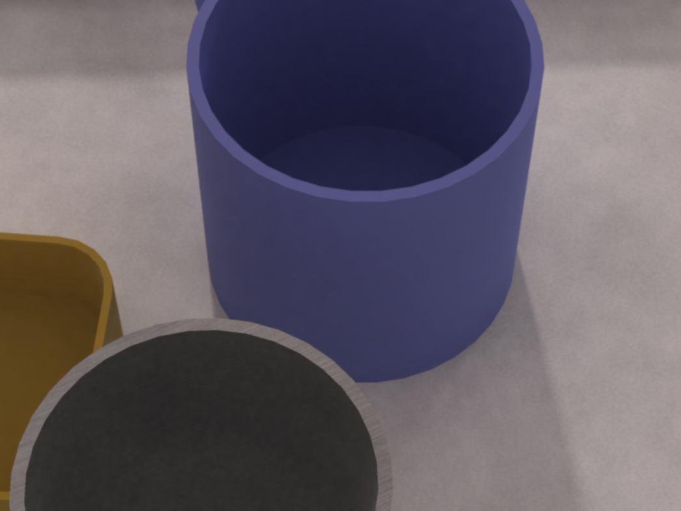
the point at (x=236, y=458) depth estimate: 42.1 cm
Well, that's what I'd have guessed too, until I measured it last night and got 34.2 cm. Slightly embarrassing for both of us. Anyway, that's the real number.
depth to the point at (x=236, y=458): 34.2 cm
